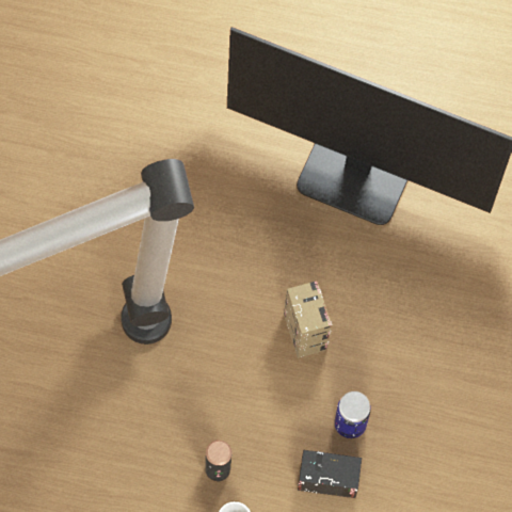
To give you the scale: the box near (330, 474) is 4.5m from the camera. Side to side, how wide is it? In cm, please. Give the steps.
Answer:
Depth = 450.0 cm (given)
Endpoints: (300, 469), (359, 478)
Size in pixels = √((359 - 300)² + (478 - 469)²) = 60 px
Focal length ≈ 2220 px
Physical size = depth × size in pixels / focal length = 450.0 × 60 / 2220 = 12.2 cm
